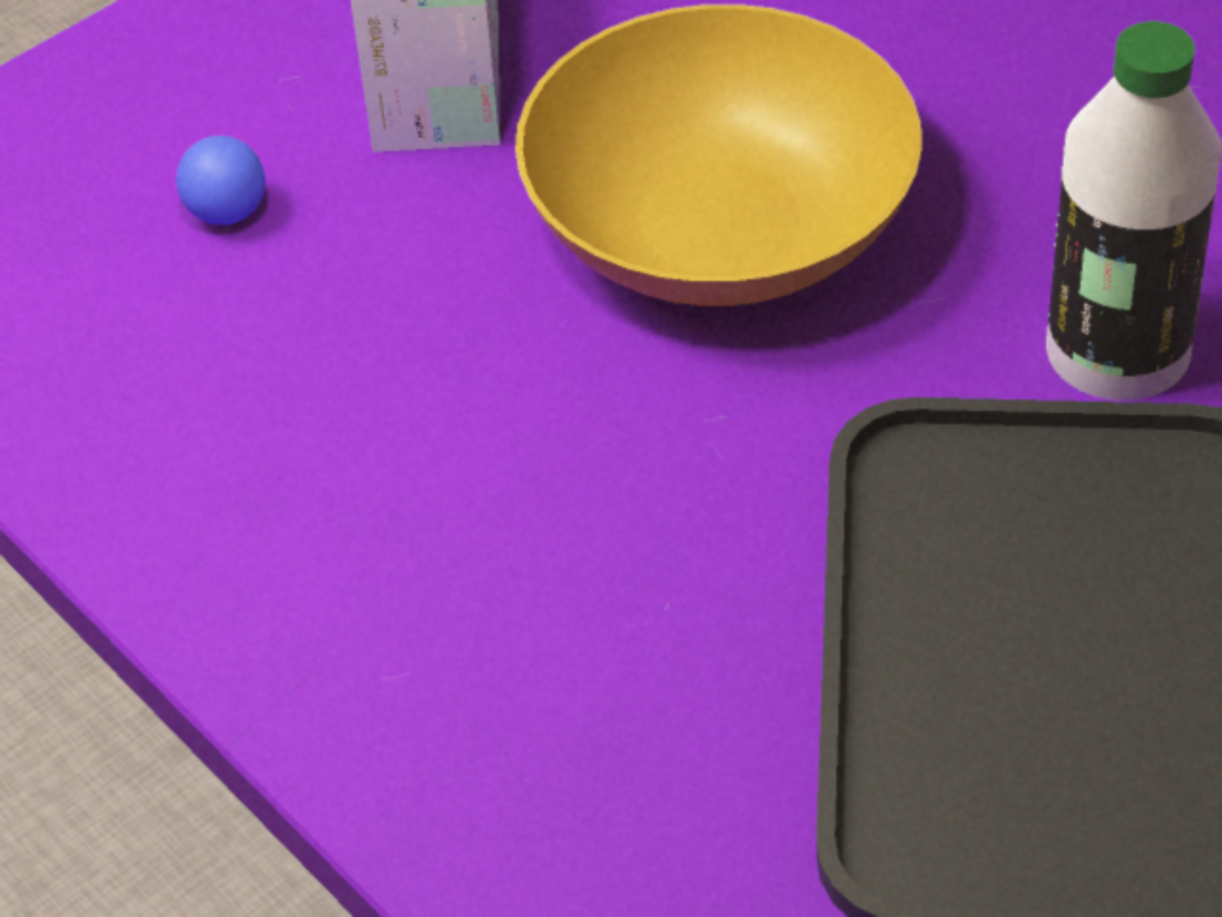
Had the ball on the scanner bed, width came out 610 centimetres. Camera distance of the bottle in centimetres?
about 115.8 centimetres
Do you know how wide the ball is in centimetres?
I think there's been a mix-up: it looks like 3.9 centimetres, not 610 centimetres.
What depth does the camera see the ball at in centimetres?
about 130.1 centimetres
